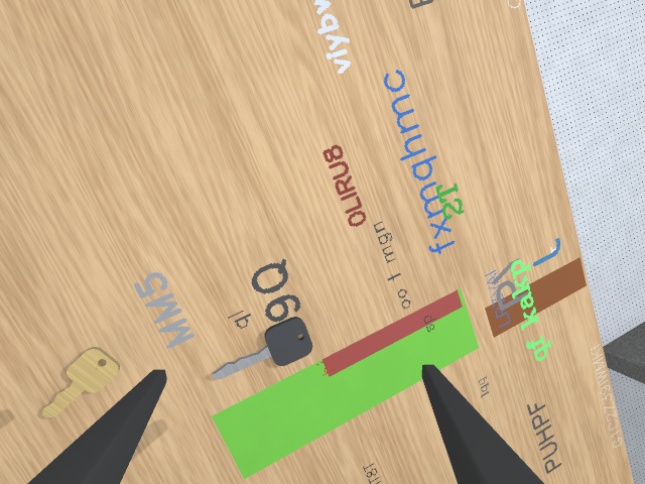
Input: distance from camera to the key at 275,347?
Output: 214 mm
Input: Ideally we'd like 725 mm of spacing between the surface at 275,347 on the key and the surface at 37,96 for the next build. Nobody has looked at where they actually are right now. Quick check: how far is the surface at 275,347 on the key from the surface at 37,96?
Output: 172 mm
